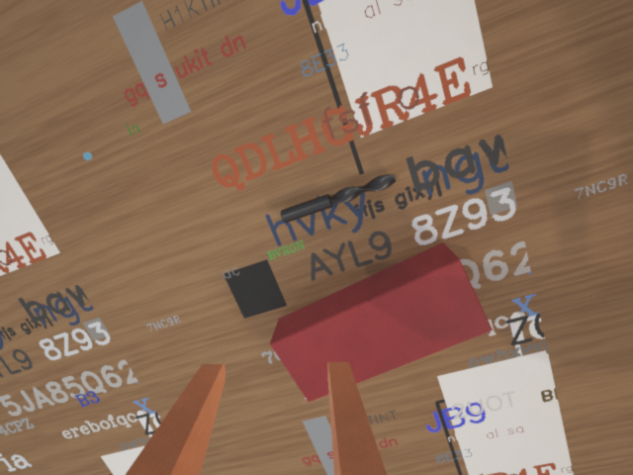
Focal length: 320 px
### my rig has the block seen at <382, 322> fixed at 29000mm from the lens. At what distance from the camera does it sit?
29000mm can't be right. It looks like about 190mm.

